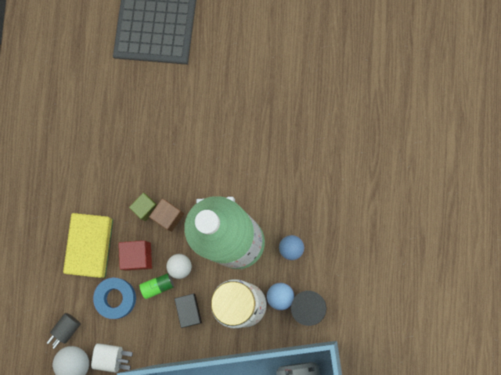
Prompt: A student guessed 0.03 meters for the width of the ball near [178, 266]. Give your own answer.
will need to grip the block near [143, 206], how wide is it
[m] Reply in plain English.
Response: It's about 0.03 meters across.

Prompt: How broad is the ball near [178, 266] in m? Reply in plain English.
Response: 0.04 meters, roughly.

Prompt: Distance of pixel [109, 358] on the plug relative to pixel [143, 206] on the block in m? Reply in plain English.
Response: That's roughly 0.25 meters.

